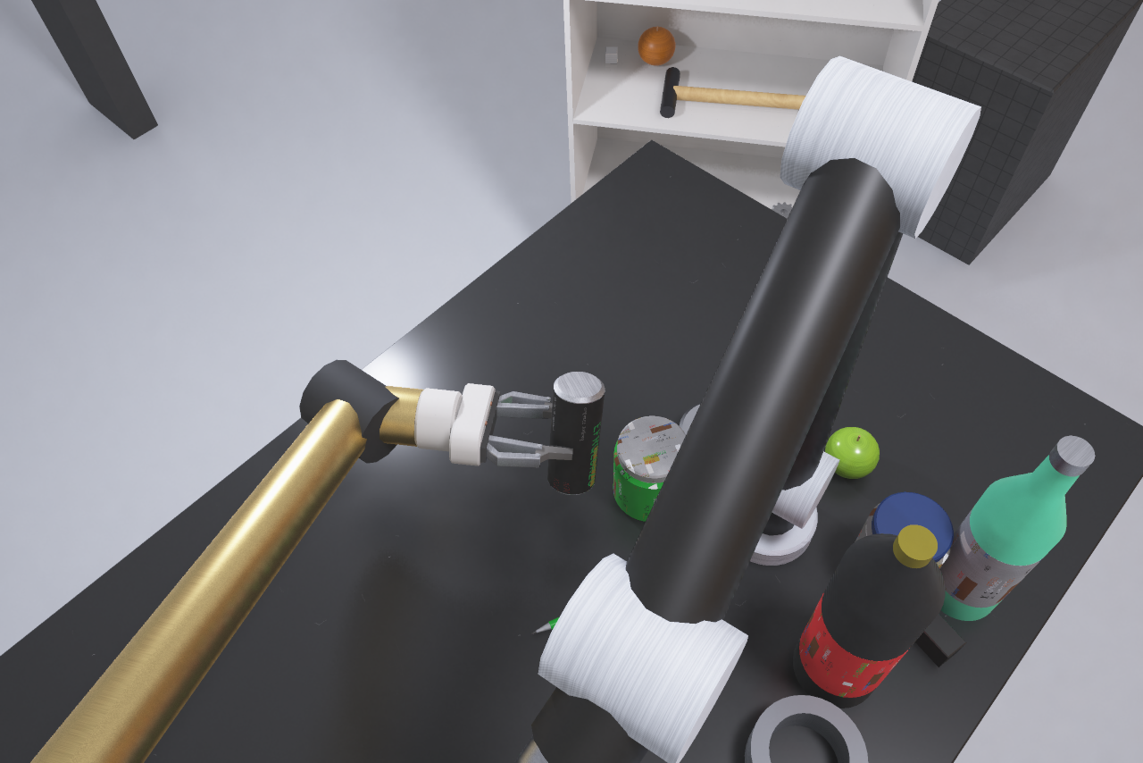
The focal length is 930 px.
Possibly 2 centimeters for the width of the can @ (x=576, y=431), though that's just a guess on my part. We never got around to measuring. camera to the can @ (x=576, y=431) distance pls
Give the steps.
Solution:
True span ~ 5.1 cm
Edge pixels: (550, 430), (599, 435)
Span in pixels = sqrt((599 - 550)**2 + (435 - 430)**2) = 49 px
Distance = focal length * true span / span in pixels = 930 * 5.1 / 49 = 96.8 cm
